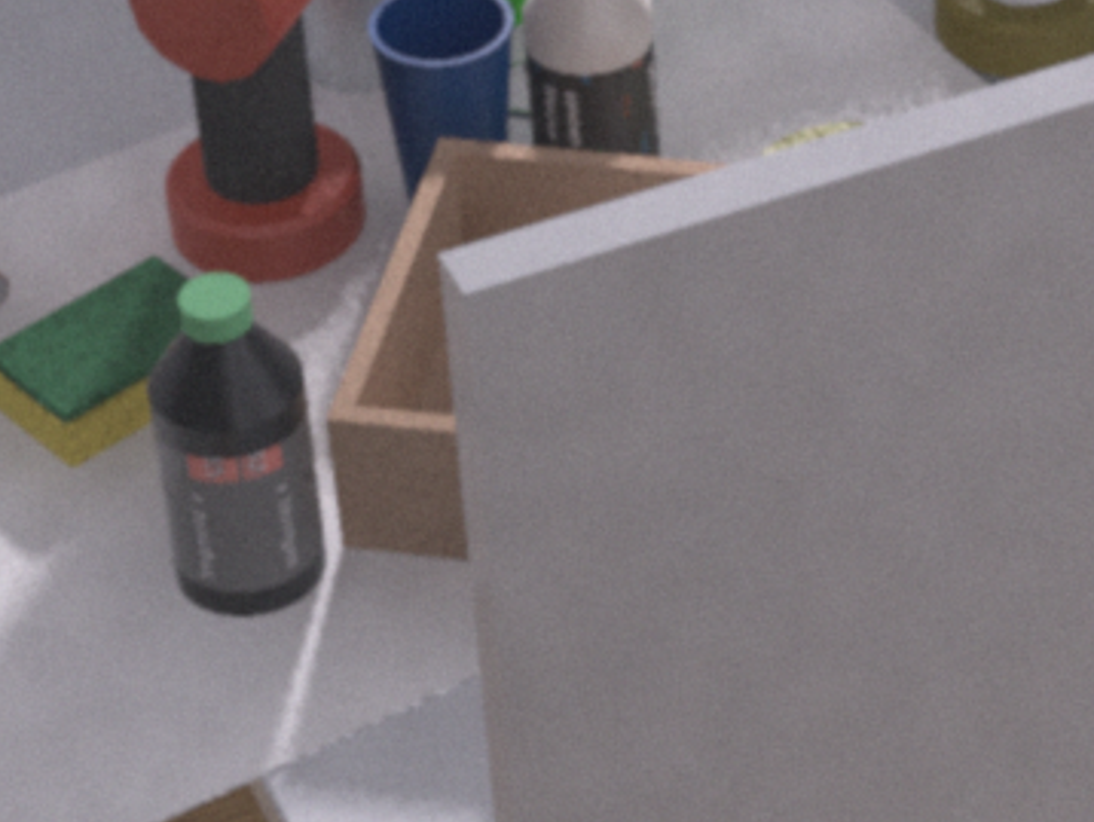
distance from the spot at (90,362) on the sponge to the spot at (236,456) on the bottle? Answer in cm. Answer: Around 17 cm.
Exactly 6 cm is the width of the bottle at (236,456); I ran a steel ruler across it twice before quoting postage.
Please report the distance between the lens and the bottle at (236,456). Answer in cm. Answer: Depth: 171 cm.
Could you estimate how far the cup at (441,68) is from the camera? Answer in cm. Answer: 190 cm.
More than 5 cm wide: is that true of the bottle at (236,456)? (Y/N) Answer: Y
